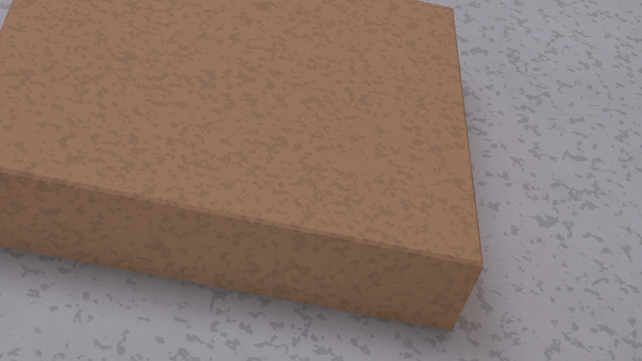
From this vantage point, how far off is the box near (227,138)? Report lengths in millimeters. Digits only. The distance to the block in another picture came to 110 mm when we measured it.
290

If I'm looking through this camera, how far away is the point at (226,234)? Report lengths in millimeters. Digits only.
274

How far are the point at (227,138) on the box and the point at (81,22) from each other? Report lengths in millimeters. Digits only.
57

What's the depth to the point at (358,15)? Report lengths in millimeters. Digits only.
348

